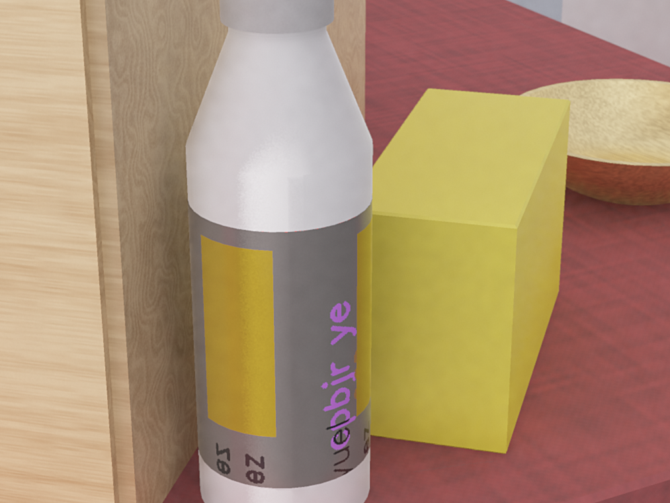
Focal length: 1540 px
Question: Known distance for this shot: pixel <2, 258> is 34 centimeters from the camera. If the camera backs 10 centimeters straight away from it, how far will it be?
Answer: It works out to 44 centimeters.

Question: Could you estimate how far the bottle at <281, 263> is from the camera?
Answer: 34 centimeters.

